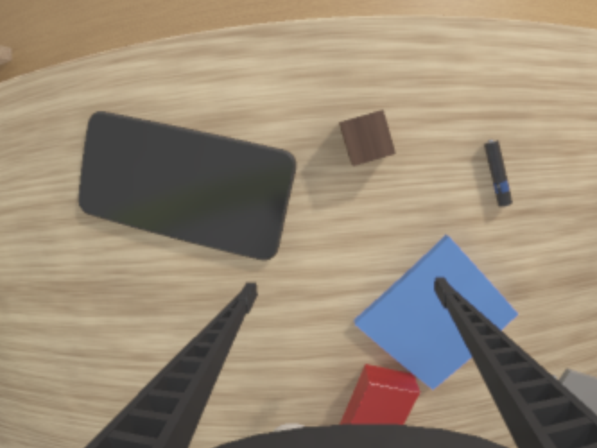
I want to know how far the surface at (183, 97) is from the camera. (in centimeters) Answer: 23.9 cm
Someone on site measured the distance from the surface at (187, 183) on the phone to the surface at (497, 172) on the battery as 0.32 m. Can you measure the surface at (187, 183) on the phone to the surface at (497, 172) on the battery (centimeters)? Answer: 32 cm
